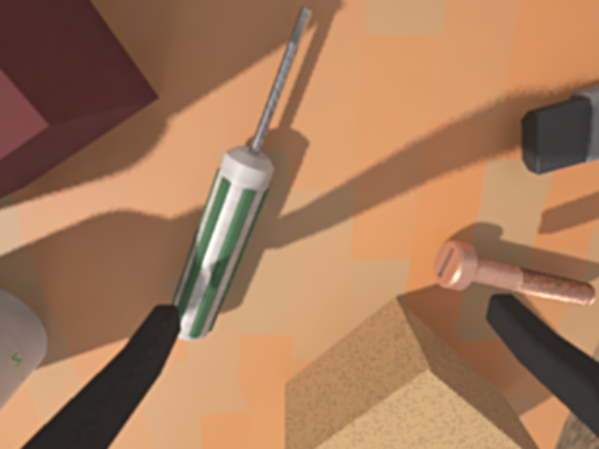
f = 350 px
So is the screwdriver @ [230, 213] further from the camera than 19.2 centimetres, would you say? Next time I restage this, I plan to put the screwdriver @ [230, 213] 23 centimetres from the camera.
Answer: No
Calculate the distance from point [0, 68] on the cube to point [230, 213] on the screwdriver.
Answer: 6.8 centimetres
